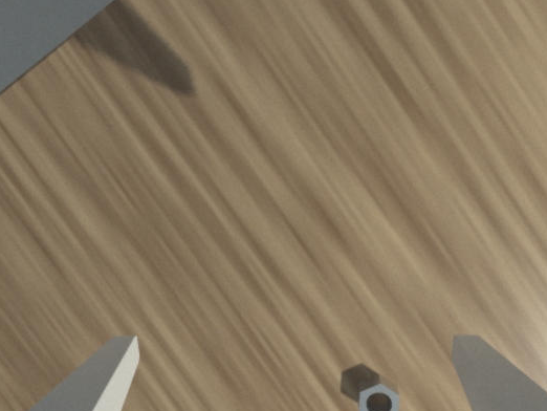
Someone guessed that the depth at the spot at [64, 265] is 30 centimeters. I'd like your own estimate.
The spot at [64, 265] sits 24 centimeters from the camera.
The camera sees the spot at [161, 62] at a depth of 22 centimeters.
